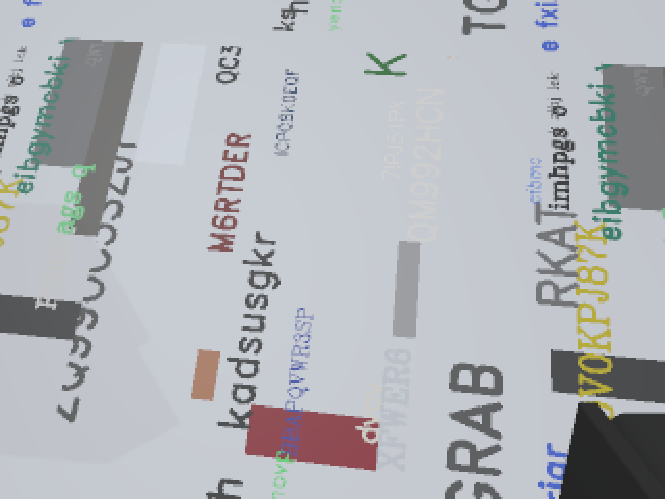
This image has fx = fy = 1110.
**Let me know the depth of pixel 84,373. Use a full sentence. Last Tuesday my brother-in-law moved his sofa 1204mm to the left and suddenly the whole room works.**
Pixel 84,373 is at a depth of 162mm.

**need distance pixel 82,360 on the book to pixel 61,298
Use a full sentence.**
As the crow flies, pixel 82,360 on the book to pixel 61,298 is 12mm.

